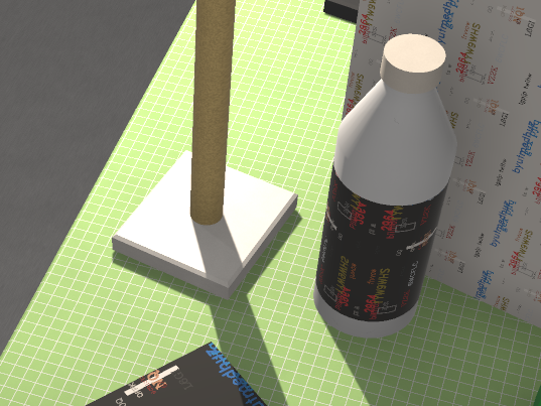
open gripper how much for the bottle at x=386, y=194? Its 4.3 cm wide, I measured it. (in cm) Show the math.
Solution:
True size = 4.3 cm (given)
Answer: 4.3 cm
